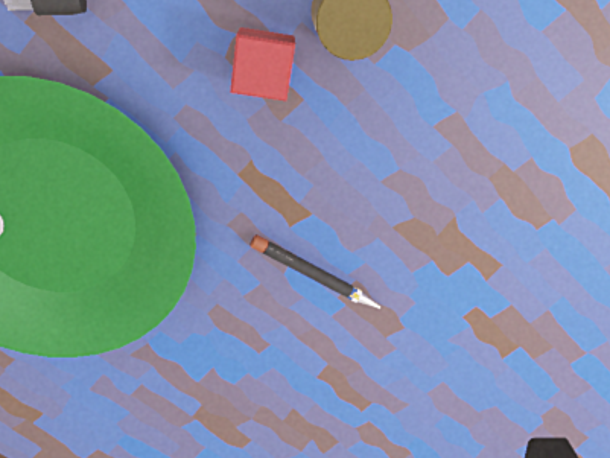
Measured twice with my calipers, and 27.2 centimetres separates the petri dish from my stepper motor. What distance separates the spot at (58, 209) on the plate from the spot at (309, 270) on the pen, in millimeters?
168

